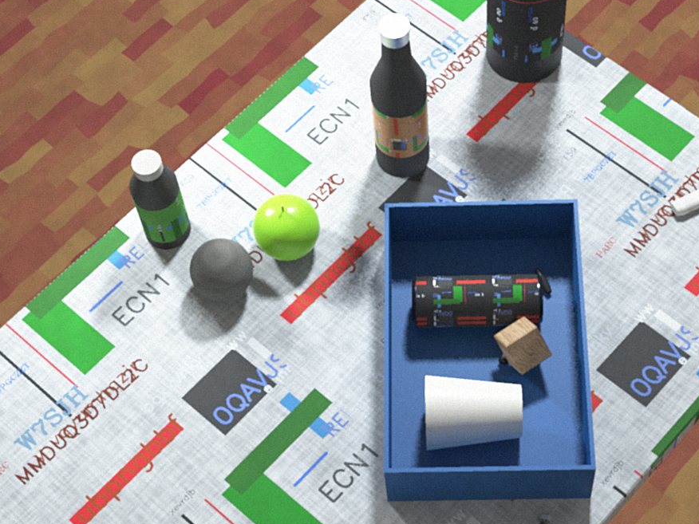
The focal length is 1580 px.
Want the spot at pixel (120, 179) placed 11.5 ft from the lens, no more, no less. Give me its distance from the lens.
about 9.5 ft

